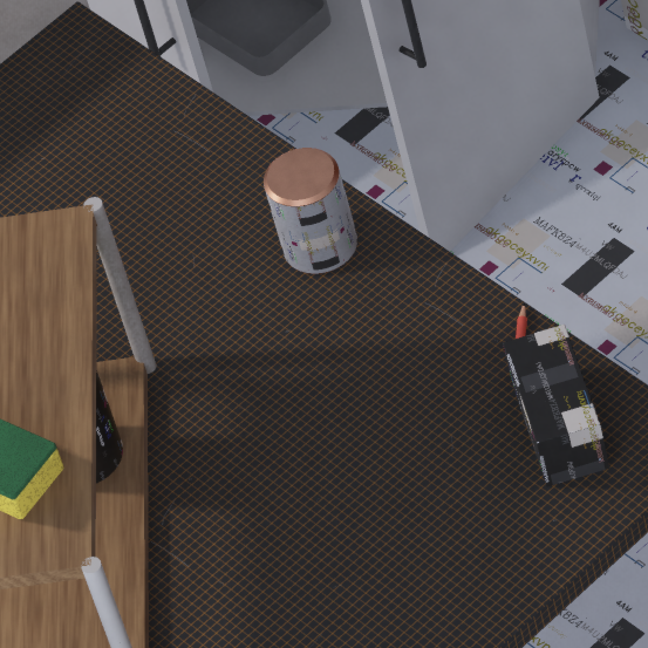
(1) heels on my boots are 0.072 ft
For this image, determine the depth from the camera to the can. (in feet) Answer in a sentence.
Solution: The camera sees the can at a depth of 14.9 ft.
